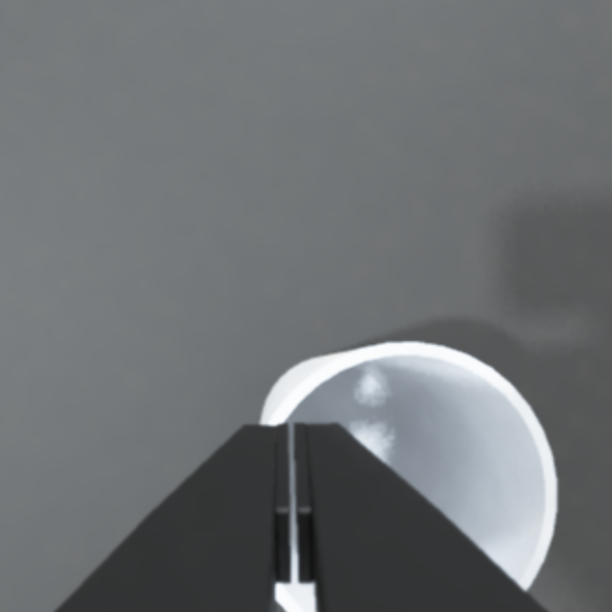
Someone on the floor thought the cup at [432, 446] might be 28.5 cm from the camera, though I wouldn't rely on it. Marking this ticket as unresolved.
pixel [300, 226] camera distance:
29.3 cm
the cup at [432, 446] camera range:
26.1 cm
